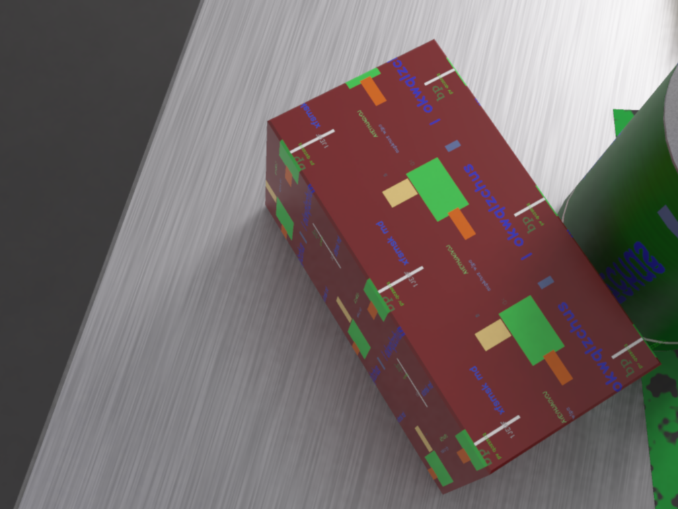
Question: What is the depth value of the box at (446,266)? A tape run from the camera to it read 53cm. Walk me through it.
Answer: Depth ≈ 53.0 cm (as stated)
There's nothing to calculate: the depth is 53.0 cm.
